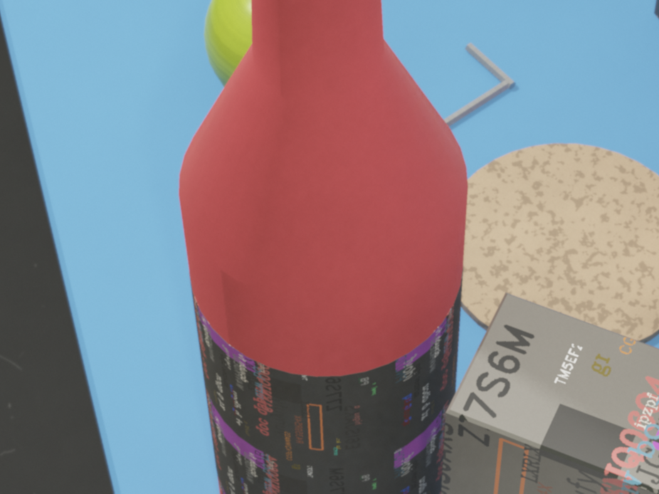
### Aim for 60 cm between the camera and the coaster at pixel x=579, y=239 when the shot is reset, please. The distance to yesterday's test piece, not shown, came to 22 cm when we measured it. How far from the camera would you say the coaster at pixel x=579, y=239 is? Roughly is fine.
73 cm

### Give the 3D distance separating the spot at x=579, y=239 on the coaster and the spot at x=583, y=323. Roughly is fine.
24 cm

